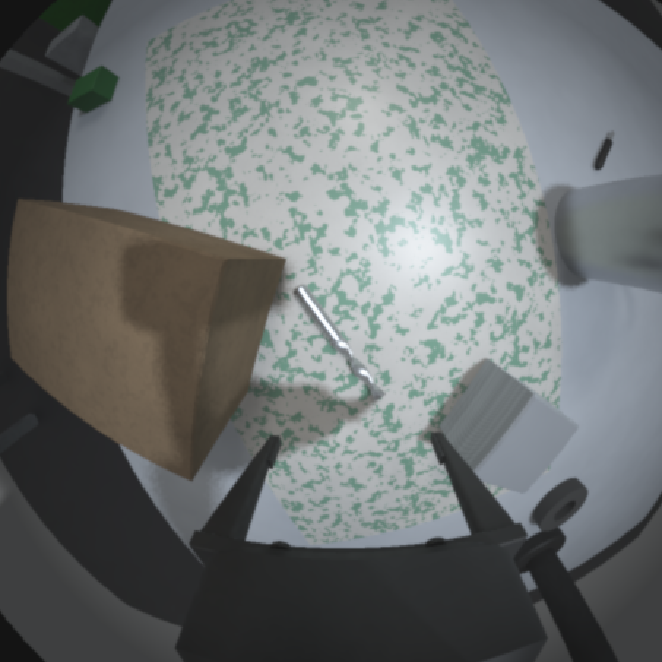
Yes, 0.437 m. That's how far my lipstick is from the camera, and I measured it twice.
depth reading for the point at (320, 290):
0.153 m.
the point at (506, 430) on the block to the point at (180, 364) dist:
0.142 m.
